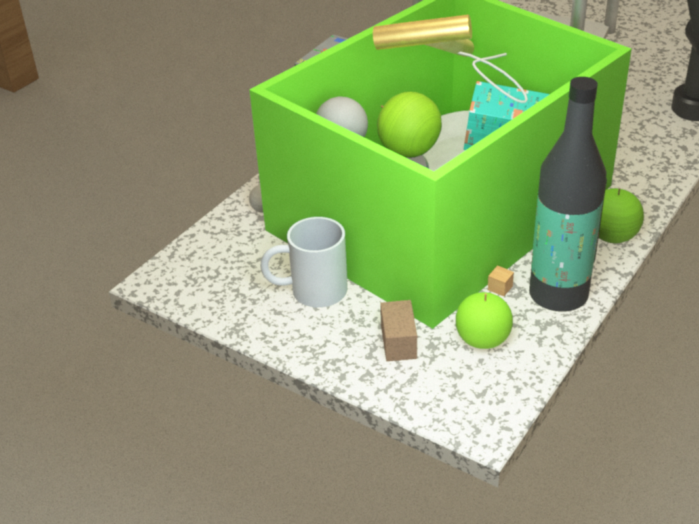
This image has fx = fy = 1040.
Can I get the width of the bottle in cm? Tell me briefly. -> Width-wise, the bottle comes in at 7.3 centimeters.
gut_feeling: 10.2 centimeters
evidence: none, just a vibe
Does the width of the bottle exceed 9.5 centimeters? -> No.
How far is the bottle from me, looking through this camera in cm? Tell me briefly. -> In camera coordinates, the bottle has a depth of 118.9 centimeters.
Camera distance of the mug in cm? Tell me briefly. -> The range from the camera to the mug is 125.7 centimeters.
